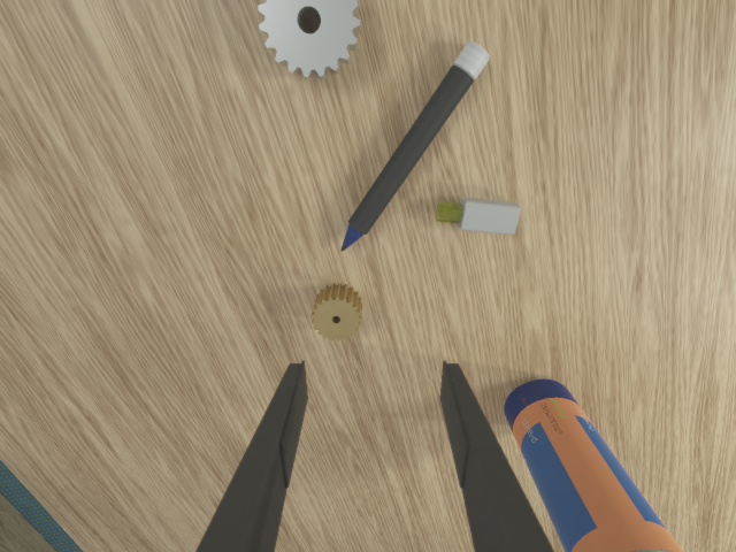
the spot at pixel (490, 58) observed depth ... 213 millimeters
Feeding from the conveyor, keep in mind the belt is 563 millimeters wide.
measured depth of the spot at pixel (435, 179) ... 240 millimeters
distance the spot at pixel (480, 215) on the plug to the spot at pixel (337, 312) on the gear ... 109 millimeters
